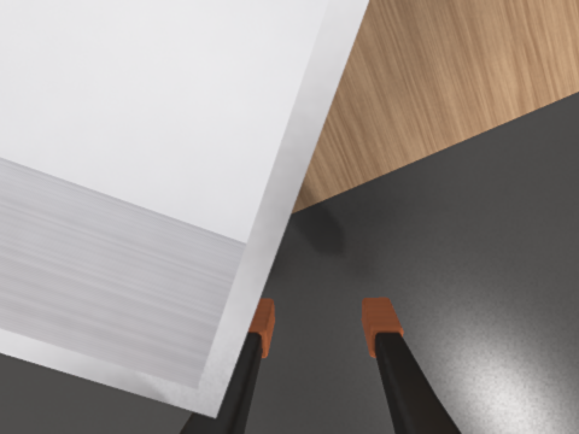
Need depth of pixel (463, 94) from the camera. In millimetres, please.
89mm
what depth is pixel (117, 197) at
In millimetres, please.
102mm
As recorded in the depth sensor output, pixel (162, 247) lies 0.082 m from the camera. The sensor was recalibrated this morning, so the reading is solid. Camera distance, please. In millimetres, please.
82mm
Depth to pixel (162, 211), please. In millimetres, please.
101mm
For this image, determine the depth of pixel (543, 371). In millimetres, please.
109mm
